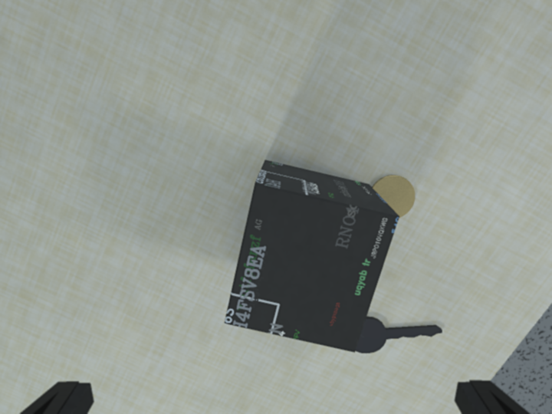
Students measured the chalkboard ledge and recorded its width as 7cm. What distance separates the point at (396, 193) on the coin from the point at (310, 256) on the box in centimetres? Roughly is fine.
8cm

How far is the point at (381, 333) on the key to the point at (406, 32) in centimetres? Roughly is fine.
17cm

